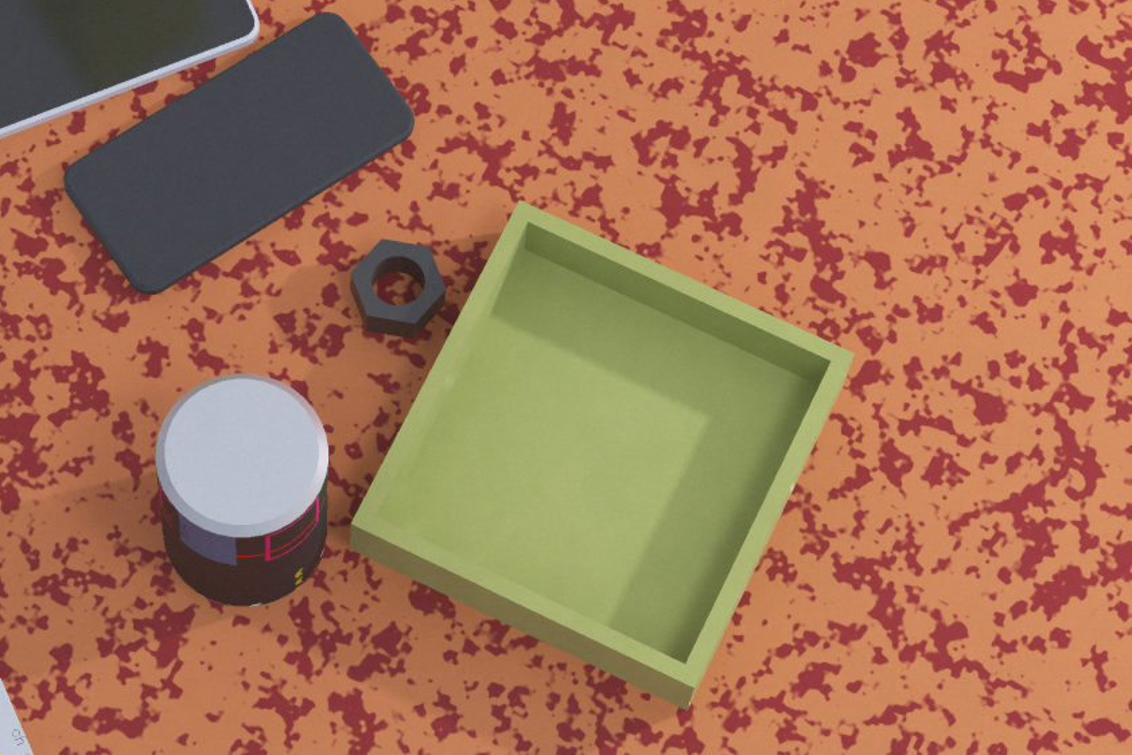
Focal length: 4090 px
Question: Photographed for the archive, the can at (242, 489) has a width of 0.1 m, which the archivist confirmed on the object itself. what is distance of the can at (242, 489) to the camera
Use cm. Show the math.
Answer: Real size ≈ 10.0 cm (from the question)
Endpoints: (159, 489), (327, 489)
Apparent size = 327 - 159 = 168 px
Depth = focal length × real size / apparent size = 4090 × 10.0 / 168 = 243.5 cm
